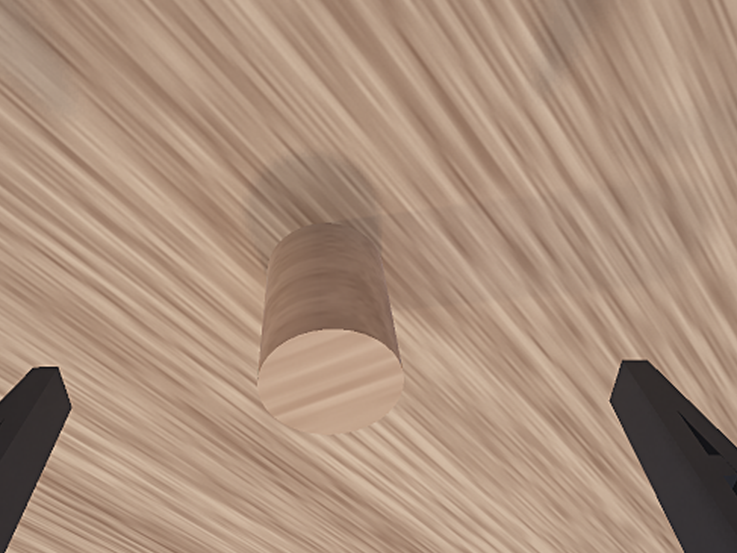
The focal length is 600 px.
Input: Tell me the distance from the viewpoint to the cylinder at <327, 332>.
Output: Looks like 5.2 inches.
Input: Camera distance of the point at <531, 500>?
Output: I'd estimate 10 inches.
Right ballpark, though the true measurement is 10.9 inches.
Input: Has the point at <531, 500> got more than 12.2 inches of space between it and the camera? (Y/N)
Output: N
